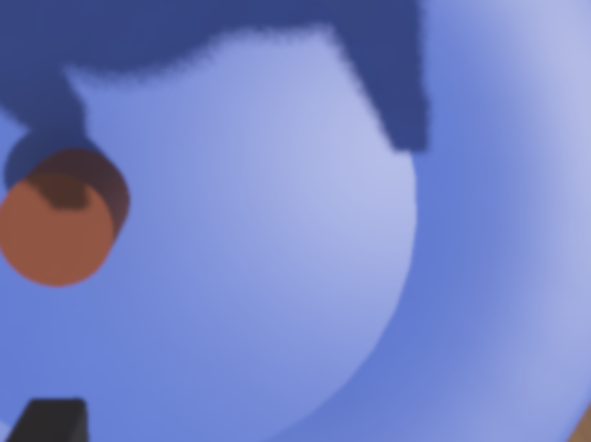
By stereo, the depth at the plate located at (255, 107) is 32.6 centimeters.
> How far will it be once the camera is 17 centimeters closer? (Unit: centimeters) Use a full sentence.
That comes to 15.6 centimeters.
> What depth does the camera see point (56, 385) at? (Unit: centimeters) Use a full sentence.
The camera sees point (56, 385) at a depth of 35.5 centimeters.
